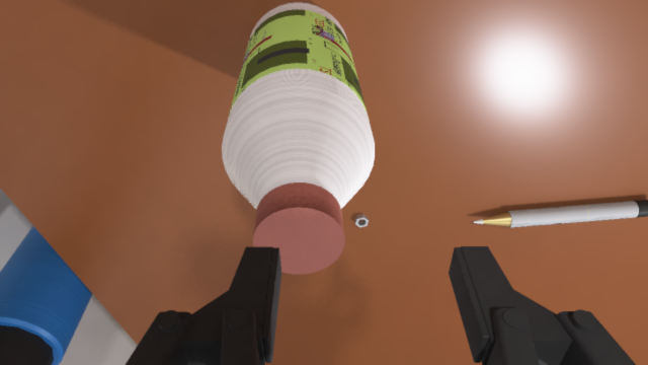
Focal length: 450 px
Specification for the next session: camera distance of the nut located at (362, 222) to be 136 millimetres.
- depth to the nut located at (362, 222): 365 millimetres.
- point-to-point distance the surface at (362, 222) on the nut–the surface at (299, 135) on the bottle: 216 millimetres.
